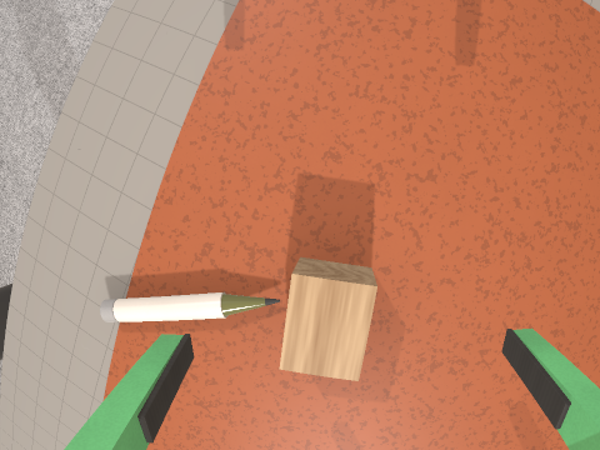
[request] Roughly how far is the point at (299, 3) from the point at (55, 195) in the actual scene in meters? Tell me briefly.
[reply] Roughly 0.188 meters.
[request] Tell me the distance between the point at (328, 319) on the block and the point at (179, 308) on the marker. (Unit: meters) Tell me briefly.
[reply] Around 0.083 meters.
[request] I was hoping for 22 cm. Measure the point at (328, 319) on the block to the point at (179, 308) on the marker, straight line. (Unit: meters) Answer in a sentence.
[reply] It comes to 0.083 meters.
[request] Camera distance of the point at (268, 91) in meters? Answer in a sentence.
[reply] The point at (268, 91) sits about 0.195 meters away.
